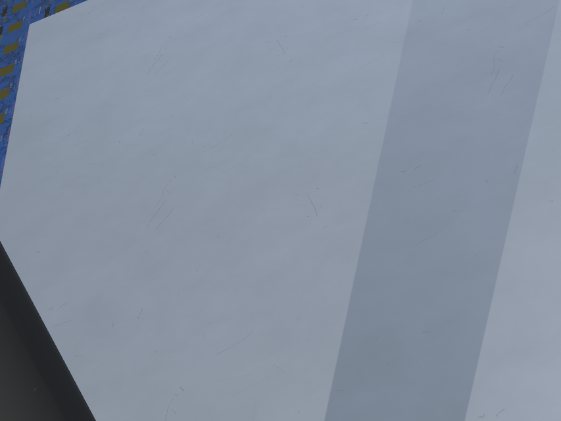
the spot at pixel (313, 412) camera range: 948 mm
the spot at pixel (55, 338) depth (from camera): 1149 mm
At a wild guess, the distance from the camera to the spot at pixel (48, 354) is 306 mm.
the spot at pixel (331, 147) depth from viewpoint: 1228 mm
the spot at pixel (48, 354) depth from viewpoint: 499 mm
